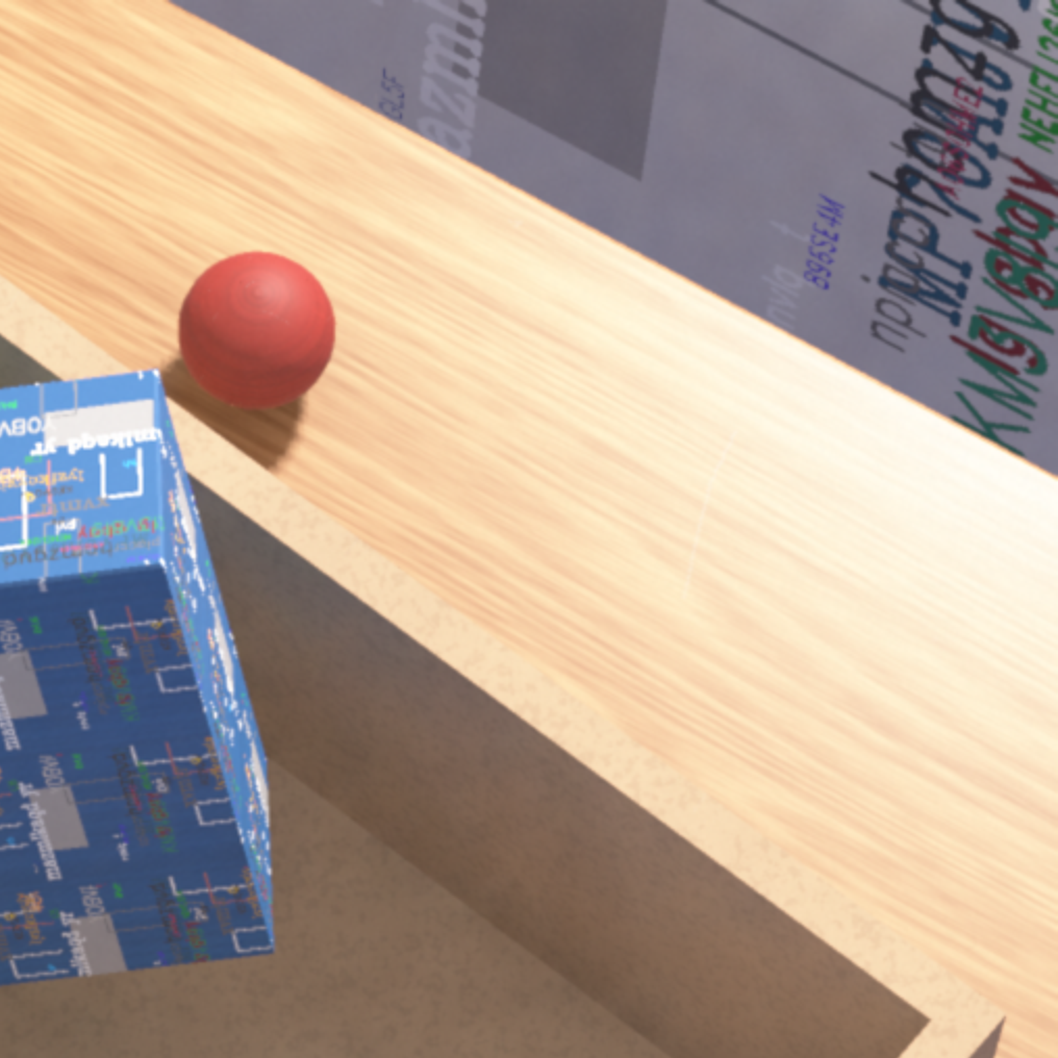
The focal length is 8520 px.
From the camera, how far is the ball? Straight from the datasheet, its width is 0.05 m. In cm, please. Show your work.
Actual size ≈ 5.0 cm, as given
Edges: (178, 331), (334, 331)
Apparent size = 334 - 178 = 156 px
Depth = focal length * actual size / apparent size = 8520 * 5.0 / 156 = 273.1 cm
